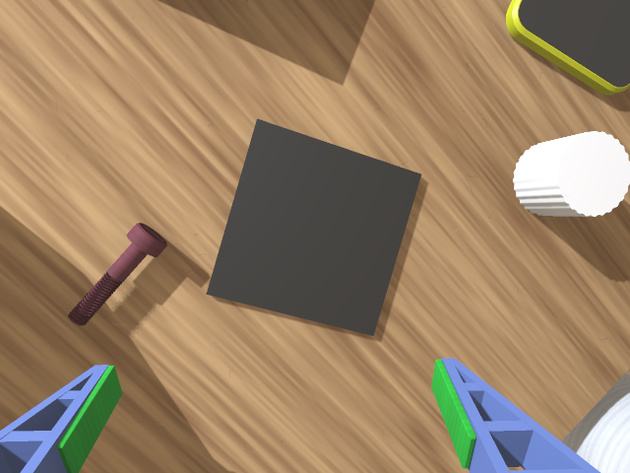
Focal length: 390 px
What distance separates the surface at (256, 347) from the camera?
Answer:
about 7.1 in
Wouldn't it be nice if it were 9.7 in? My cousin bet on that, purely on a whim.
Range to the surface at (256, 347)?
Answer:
about 7.1 in
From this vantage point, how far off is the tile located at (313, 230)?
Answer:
about 7 in
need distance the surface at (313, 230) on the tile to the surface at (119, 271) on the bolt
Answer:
about 3.3 in
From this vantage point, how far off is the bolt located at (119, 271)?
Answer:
about 6.2 in
